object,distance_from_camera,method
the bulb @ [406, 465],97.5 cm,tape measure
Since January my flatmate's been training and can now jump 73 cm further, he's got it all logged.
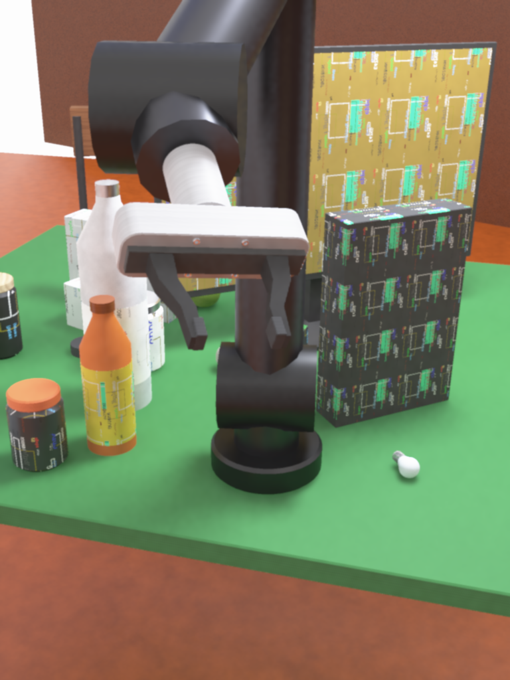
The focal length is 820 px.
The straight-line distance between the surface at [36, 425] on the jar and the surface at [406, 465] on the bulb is 44.1 cm.
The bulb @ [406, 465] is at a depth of 97.5 cm.
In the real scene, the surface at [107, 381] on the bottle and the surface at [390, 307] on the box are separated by 37.1 cm, point to point.
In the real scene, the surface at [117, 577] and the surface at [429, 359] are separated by 104.6 cm, point to point.
